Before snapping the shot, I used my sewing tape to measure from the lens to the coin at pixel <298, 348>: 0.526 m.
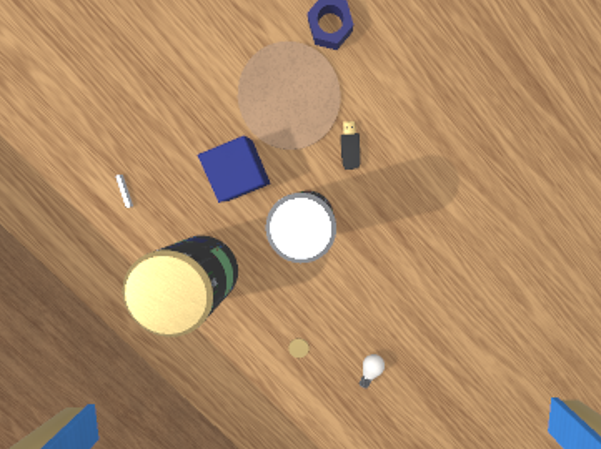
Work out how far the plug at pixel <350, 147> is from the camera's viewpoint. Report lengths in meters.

That's 0.49 m.

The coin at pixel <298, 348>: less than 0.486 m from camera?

No

